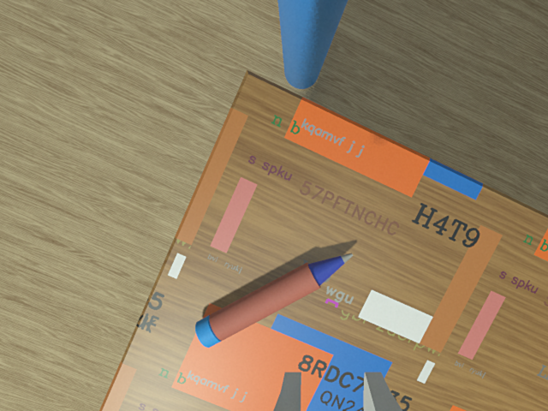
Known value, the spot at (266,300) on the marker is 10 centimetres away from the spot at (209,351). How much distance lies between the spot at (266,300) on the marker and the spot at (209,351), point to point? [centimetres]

10

